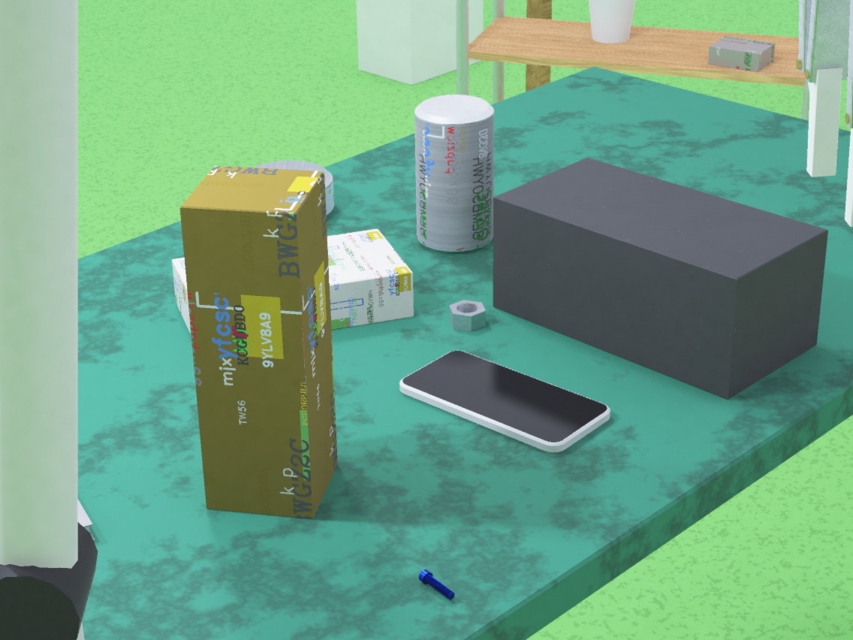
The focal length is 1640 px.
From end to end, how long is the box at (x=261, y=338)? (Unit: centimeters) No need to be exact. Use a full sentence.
Along its longest axis, the box at (x=261, y=338) measures 22cm.
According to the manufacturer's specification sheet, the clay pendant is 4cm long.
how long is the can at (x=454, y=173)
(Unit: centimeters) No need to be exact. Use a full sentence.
Along its longest axis, the can at (x=454, y=173) measures 13cm.
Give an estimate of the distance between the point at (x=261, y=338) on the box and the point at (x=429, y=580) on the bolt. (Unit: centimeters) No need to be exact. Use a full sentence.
The vector from the point at (x=261, y=338) on the box to the point at (x=429, y=580) on the bolt has a length of 17cm.
